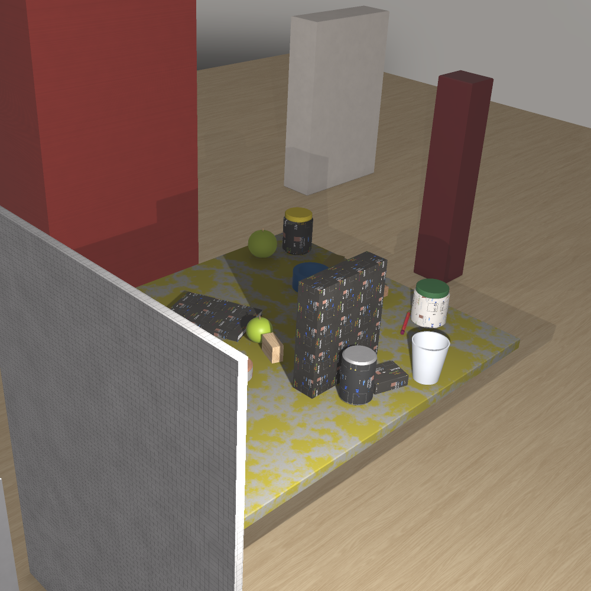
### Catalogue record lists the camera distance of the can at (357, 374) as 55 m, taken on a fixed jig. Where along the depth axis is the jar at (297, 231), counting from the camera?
2.39 m

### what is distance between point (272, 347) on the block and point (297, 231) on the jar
0.57 m

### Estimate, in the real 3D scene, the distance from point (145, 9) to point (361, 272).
1.91 m

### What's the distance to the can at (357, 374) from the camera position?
Roughly 1.77 m. The 55 m figure must have the wrong number or unit.

